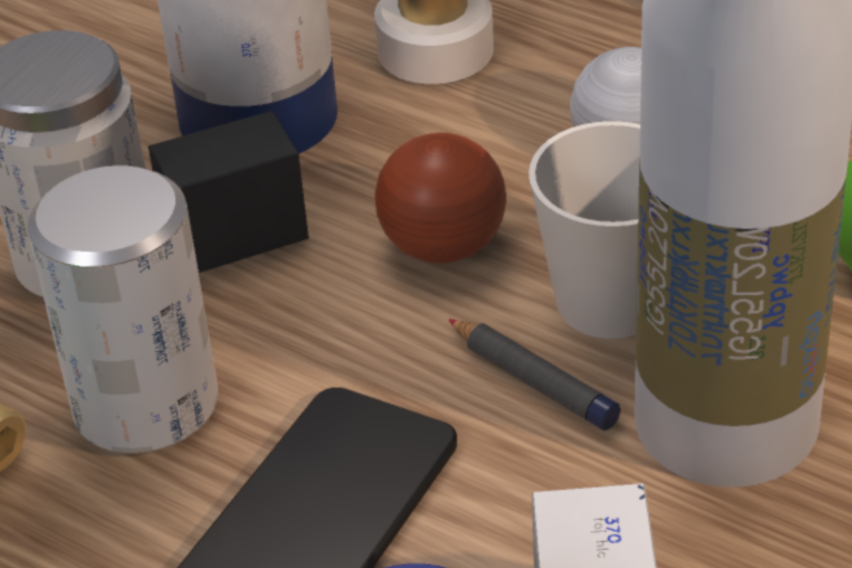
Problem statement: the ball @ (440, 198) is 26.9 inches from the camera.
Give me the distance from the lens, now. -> 26.9 inches.
